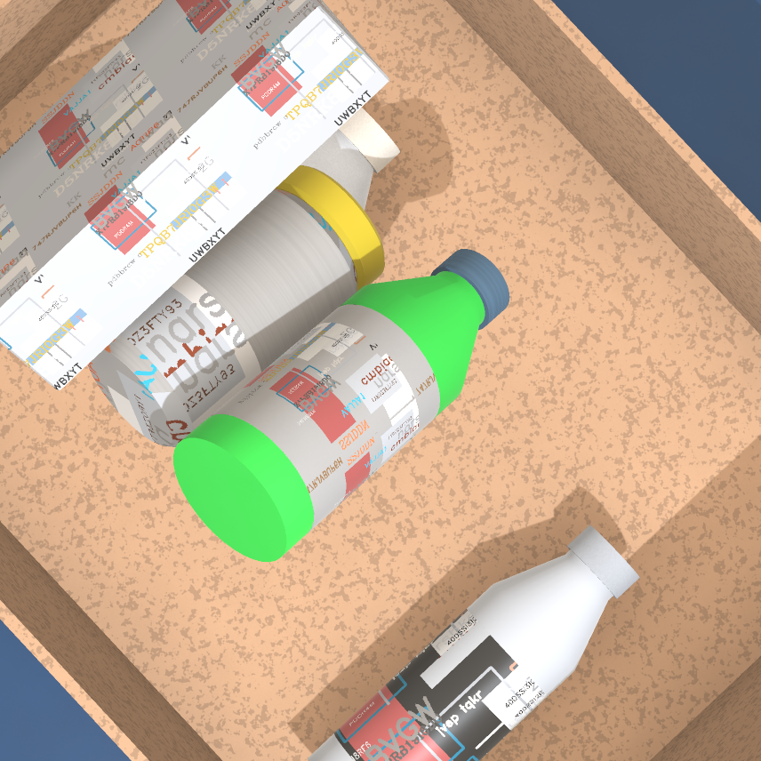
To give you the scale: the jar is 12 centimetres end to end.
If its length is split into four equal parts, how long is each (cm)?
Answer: 3 cm.
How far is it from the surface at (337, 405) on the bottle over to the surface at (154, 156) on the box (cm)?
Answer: 11.1 cm.
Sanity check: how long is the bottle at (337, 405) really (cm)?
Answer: 15.1 cm.
